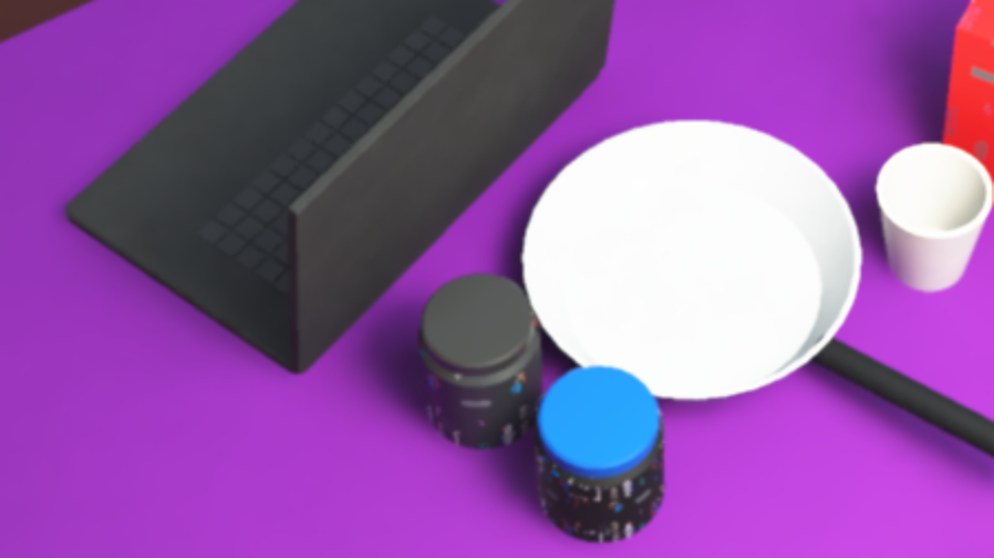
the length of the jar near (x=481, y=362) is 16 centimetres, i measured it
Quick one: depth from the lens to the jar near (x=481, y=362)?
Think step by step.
Real size = 16.0 cm (as stated)
Edges: (474, 276), (487, 448)
Size in pixels = √((487 − 474)² + (448 − 276)²) = 172 px
Focal length ≈ 2500 px
Depth = focal length × real size / size in pixels = 2500 × 16.0 / 172 = 232.6 cm
